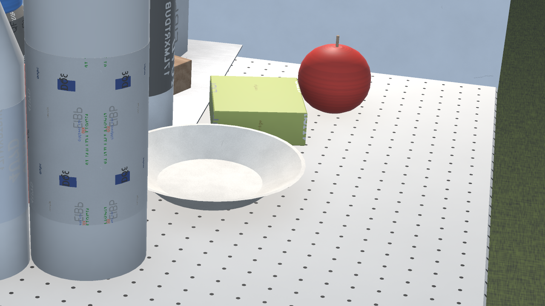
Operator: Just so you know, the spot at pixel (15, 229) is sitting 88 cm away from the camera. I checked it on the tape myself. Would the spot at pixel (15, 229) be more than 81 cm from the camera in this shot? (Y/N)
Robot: Y
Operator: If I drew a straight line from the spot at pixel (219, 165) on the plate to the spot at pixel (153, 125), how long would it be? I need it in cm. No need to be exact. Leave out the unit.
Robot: 9
